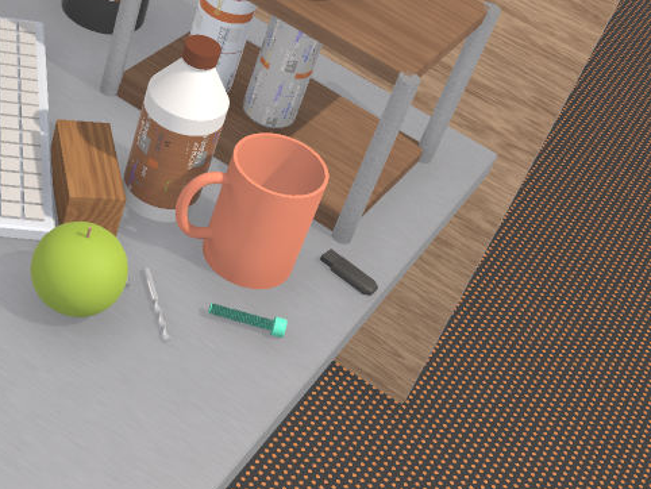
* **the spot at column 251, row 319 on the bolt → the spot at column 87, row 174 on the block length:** 18.1 cm
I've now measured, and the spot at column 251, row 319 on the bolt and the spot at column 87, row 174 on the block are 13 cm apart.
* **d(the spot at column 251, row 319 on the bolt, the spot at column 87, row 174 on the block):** 13 cm
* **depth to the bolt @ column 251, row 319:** 72.9 cm
